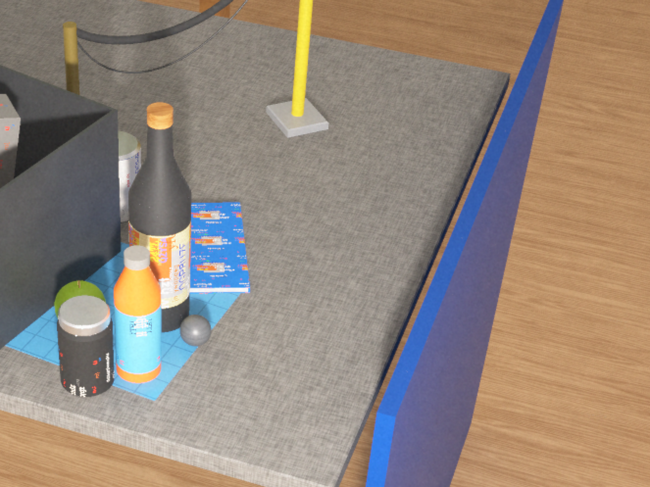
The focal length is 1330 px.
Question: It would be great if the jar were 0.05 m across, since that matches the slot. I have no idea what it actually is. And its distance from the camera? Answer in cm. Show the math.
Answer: Actual size: about 6.4 cm
Edge pixels: (57, 347), (112, 345)
Size in pixels = sqrt((112 - 57)^2 + (347 - 345)^2) = 55 px
Distance from the camera = focal length * actual size / size in pixels = 1330 * 6.4 / 55 = 154.8 cm
